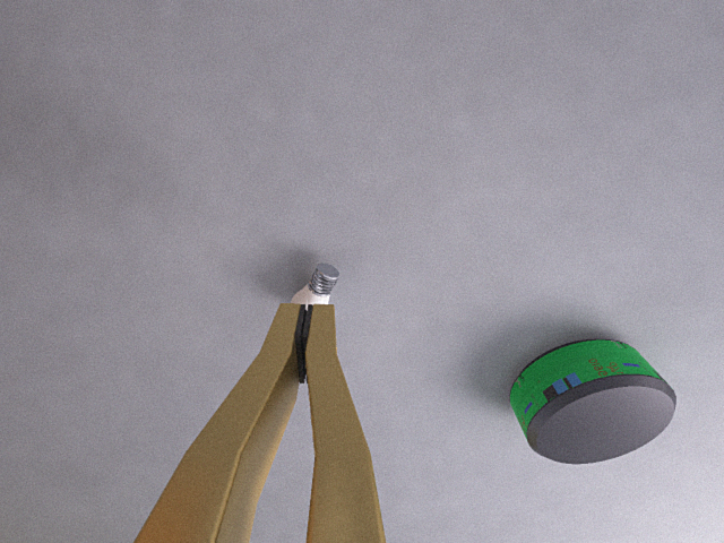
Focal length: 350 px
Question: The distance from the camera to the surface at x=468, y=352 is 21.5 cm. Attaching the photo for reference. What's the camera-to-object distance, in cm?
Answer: 21.5 cm

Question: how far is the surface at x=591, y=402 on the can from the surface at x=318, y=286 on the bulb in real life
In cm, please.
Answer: 16 cm

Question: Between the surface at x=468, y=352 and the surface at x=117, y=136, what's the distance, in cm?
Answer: 20.8 cm

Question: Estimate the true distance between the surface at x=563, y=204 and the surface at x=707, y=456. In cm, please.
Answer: 30.5 cm

